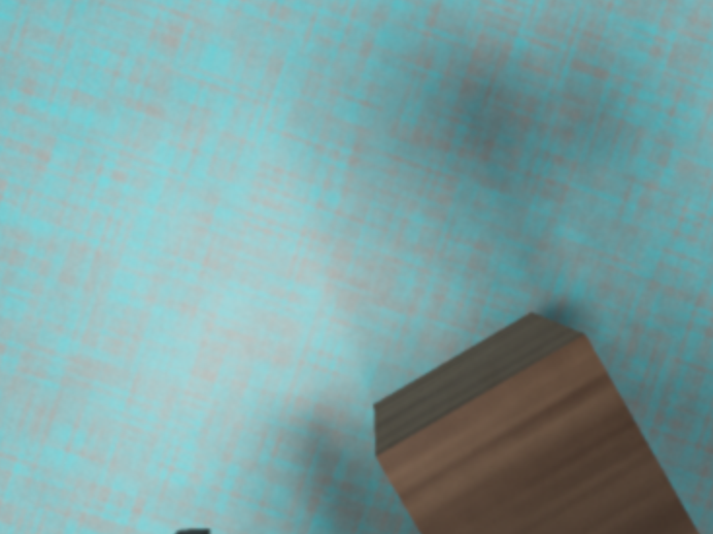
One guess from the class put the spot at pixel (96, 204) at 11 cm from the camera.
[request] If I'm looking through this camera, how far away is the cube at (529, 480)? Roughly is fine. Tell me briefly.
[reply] Roughly 10 cm from the viewpoint.
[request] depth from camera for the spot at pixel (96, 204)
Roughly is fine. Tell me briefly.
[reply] The depth is 14 cm.
